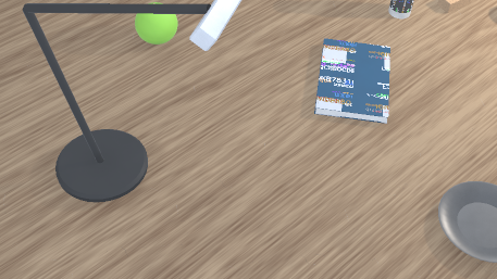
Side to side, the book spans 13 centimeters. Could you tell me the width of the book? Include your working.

Real size ≈ 13.0 cm (given)
There's nothing to calculate: the width is 13.0 cm.
